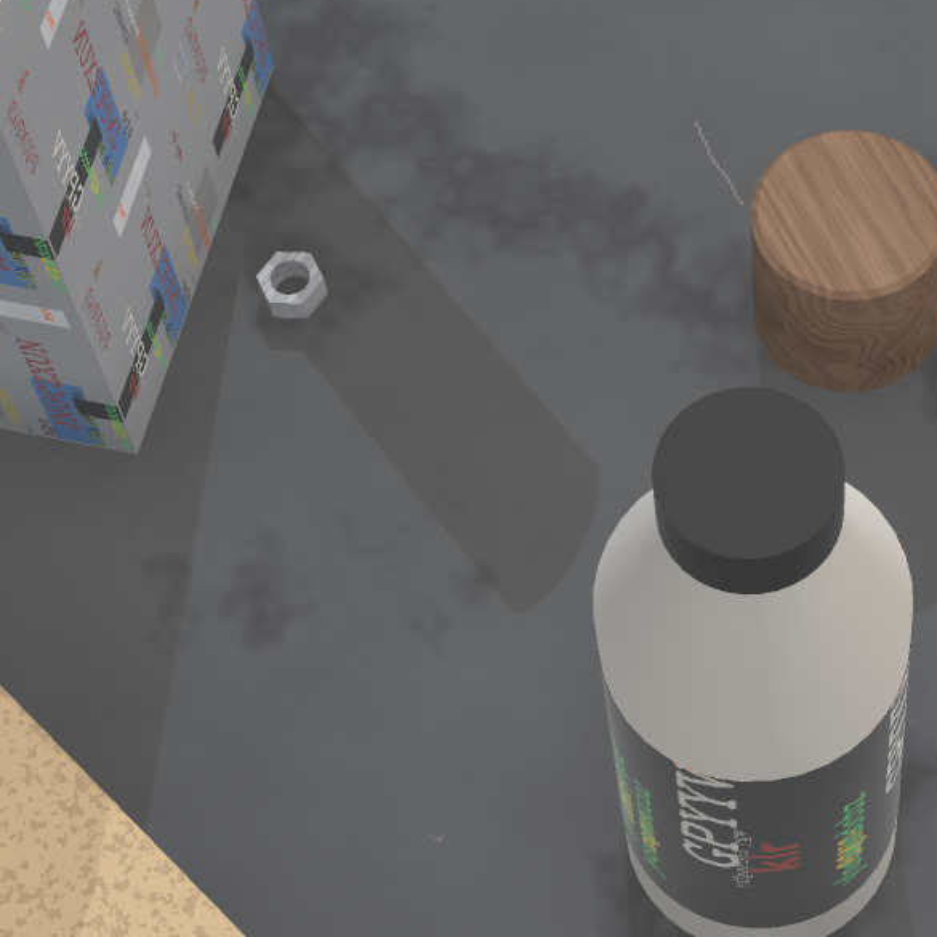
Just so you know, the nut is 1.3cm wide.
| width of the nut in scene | 1.3cm. |
